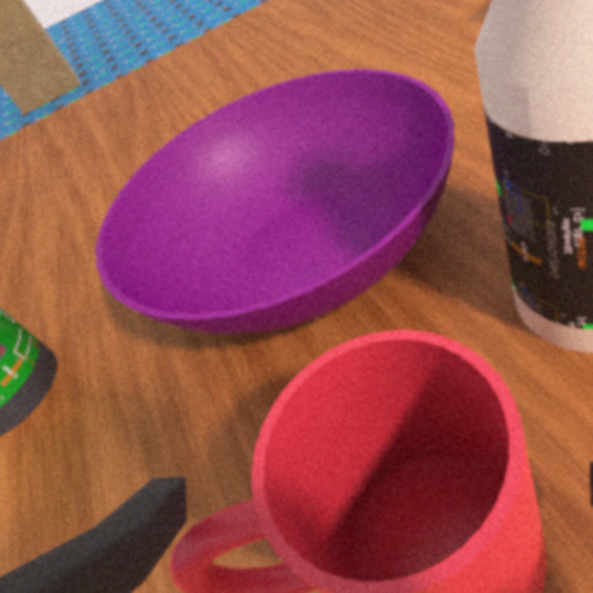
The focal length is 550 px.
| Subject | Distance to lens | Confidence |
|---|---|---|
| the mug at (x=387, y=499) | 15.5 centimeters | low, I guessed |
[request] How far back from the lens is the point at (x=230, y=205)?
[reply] 33.9 centimeters or so.
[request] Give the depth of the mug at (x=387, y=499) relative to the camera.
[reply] Depth: 19.4 centimeters.
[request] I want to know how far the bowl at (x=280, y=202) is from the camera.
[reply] About 33.7 centimeters from the camera.
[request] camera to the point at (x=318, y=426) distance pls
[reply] I'd say 16.2 centimeters.
